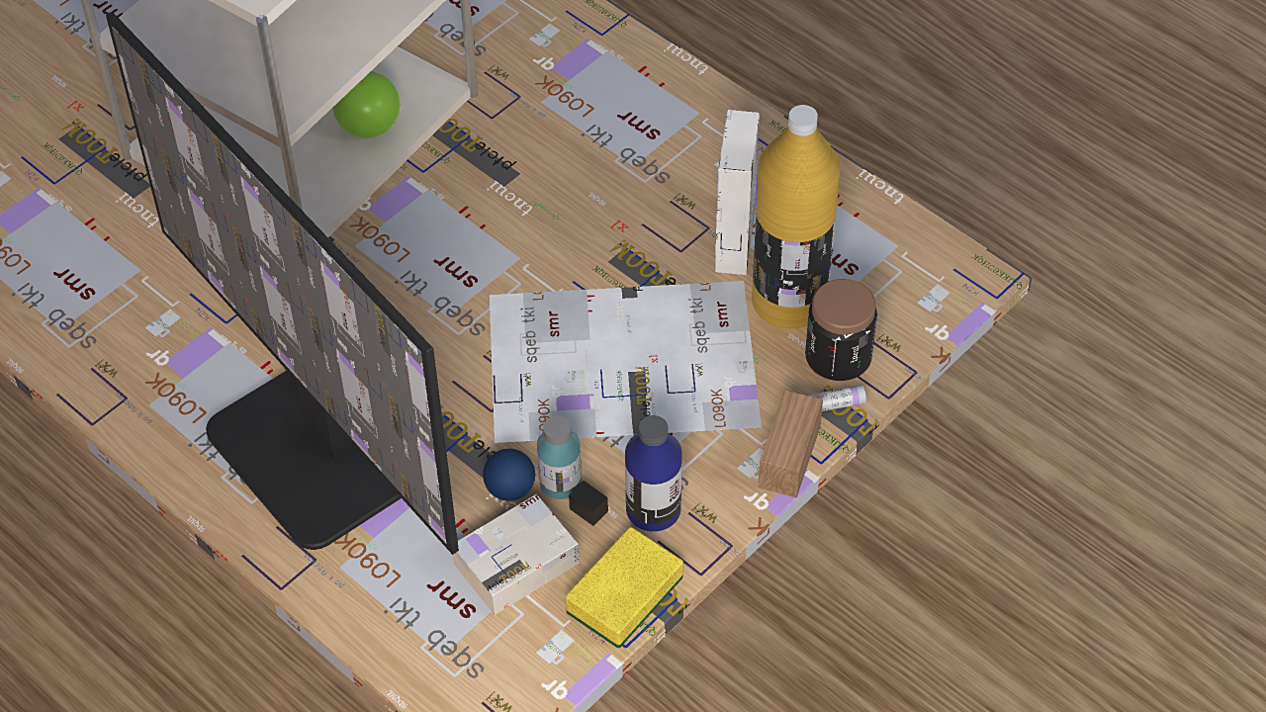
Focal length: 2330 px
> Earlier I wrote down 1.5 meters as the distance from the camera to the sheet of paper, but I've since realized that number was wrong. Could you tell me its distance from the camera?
Approximately 2.65 meters
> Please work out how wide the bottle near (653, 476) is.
Approximately 0.06 meters
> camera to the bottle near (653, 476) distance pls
Approximately 2.42 meters
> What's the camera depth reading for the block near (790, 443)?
Approximately 2.51 meters
